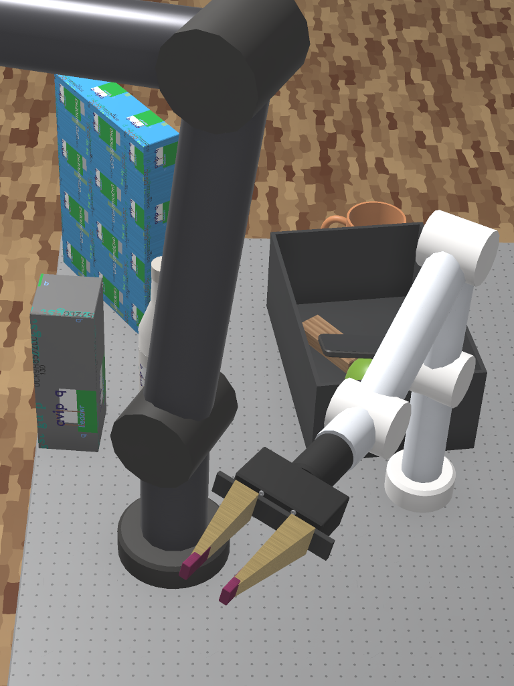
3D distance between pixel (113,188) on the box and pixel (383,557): 0.6 m
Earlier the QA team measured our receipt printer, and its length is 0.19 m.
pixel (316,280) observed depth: 2 m
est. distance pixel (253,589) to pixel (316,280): 0.5 m
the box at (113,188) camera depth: 1.9 m
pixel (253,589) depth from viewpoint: 1.7 m
